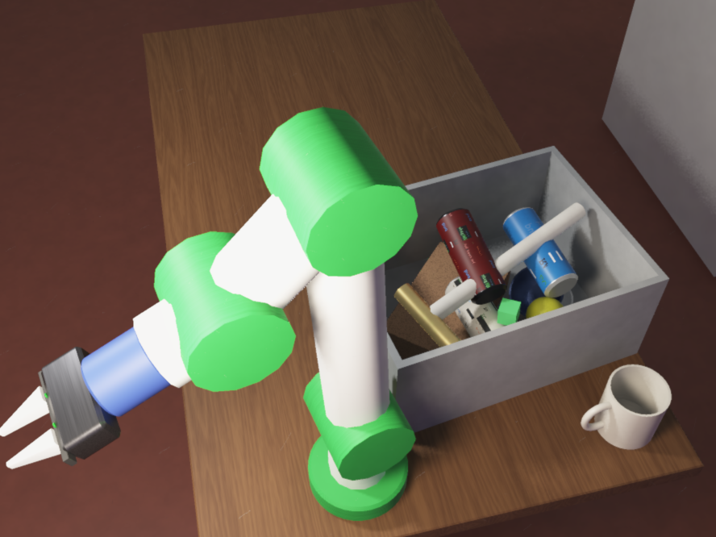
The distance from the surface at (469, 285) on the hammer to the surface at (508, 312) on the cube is 6.4 centimeters.
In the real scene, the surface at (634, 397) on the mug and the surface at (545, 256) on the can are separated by 23.7 centimeters, point to point.
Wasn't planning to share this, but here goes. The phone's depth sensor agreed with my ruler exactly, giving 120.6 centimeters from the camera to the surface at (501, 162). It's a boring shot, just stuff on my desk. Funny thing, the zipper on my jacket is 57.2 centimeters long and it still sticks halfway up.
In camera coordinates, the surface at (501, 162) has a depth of 120.6 centimeters.
